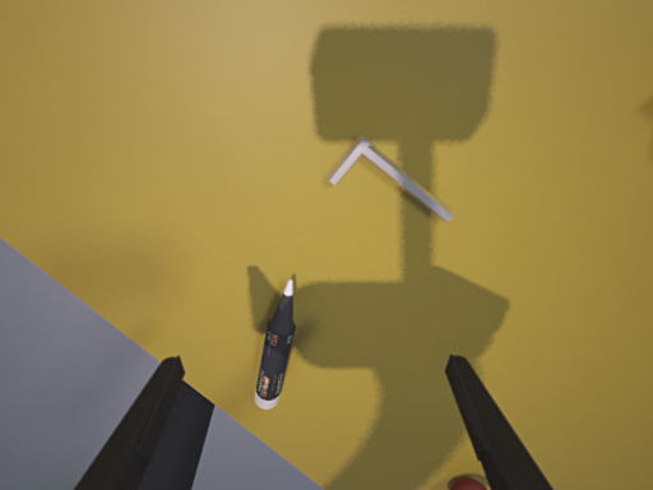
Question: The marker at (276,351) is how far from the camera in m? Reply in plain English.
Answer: In camera coordinates, the marker at (276,351) has a depth of 0.21 metres.

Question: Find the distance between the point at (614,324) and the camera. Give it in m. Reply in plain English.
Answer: The distance between the lens and the point at (614,324) is 0.24 metres.

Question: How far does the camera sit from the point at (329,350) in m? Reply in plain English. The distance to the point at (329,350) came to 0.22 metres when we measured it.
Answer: The distance from the camera to the point at (329,350) is 0.22 metres.

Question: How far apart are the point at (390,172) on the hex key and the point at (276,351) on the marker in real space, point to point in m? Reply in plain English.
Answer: The segment joining the point at (390,172) on the hex key and the point at (276,351) on the marker has a length of 0.12 metres.

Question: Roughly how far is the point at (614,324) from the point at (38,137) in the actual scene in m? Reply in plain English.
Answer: The Euclidean distance from the point at (614,324) to the point at (38,137) measures 0.34 metres.

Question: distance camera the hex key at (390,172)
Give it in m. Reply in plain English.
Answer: In camera coordinates, the hex key at (390,172) has a depth of 0.15 metres.

